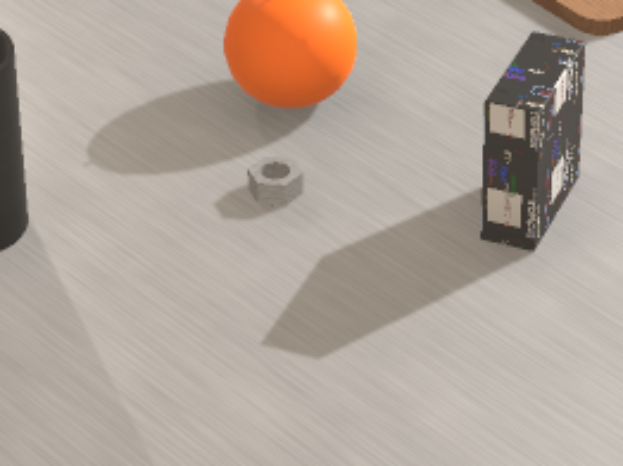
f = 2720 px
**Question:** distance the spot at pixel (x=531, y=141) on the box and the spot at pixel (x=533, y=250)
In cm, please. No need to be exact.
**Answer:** 7 cm

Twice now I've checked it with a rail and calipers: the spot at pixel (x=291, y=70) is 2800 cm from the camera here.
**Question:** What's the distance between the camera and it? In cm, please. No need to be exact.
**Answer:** About 148 cm, going by the photo. Is 2800 cm a typo?

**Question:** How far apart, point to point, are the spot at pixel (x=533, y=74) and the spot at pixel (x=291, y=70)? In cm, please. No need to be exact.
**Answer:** 16 cm

